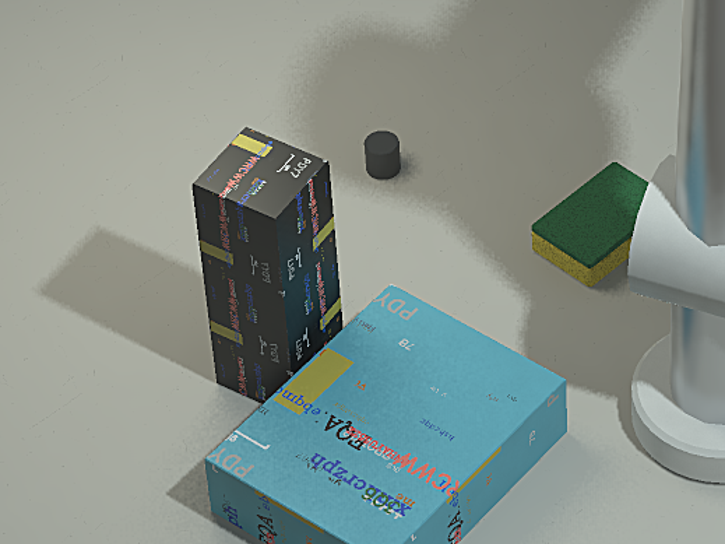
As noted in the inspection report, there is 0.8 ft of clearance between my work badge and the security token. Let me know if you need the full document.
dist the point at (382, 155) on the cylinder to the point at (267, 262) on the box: 0.9 ft.
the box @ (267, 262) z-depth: 8.1 ft.
